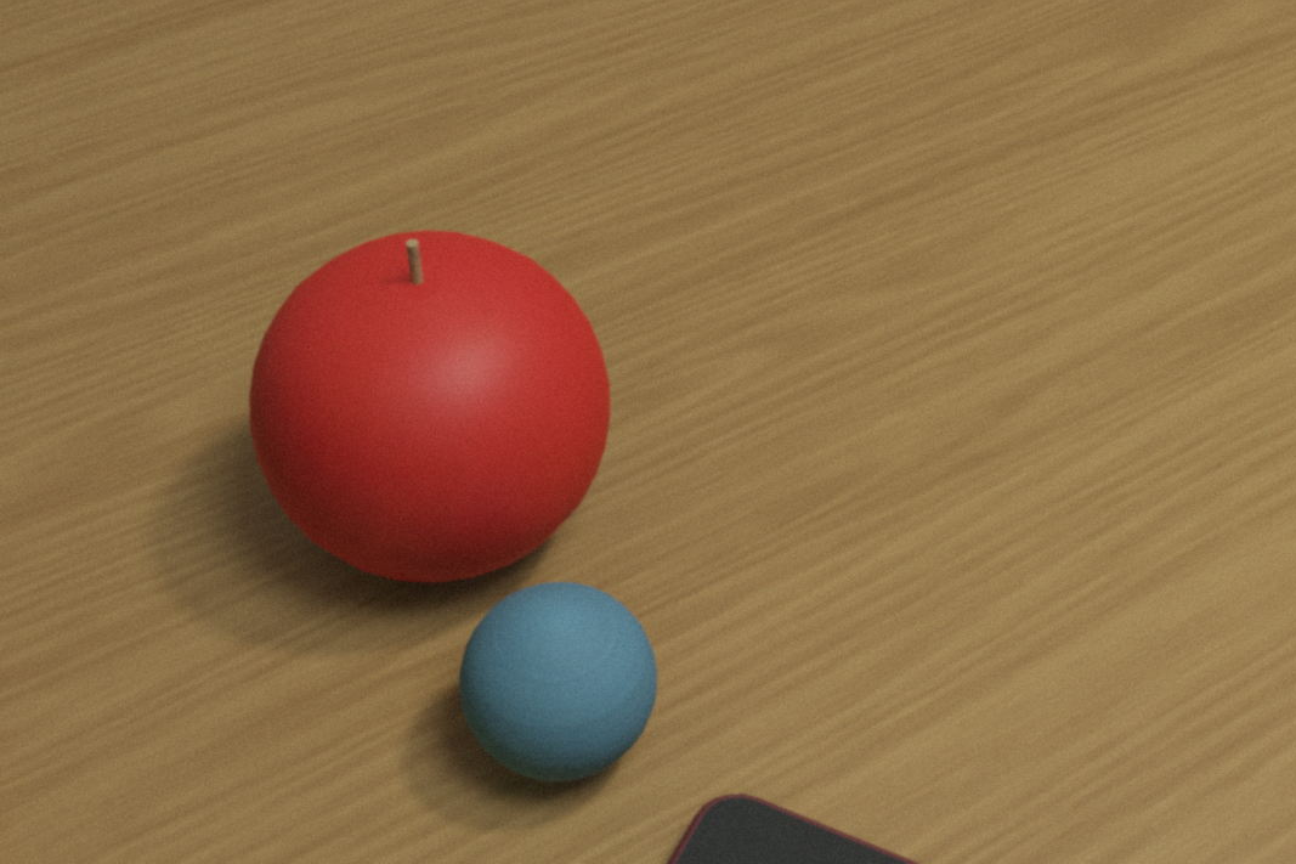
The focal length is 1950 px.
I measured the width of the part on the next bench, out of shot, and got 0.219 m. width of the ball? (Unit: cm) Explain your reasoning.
Depth ≈ 38.4 cm
Edge pixels: (459, 681), (656, 681)
Size in pixels = 656 - 459 = 197 px
Actual size = depth × size in pixels / focal length = 38.4 × 197 / 1950 = 3.9 cm
